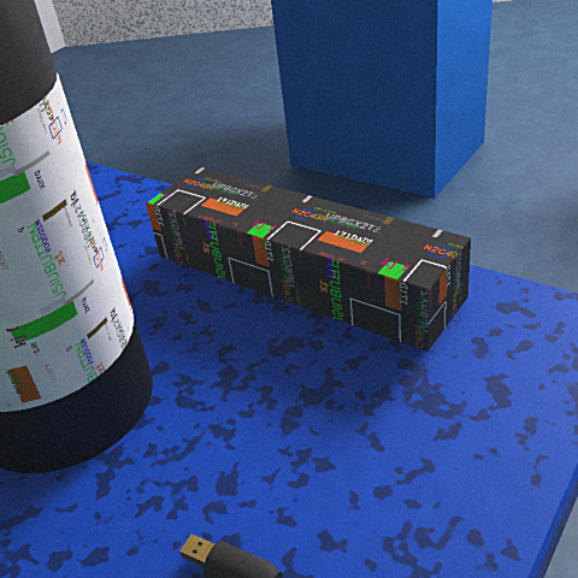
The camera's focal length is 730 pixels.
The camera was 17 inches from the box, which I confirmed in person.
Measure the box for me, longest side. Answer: 8.6 inches end to end.
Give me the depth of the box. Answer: 17 inches from the camera.
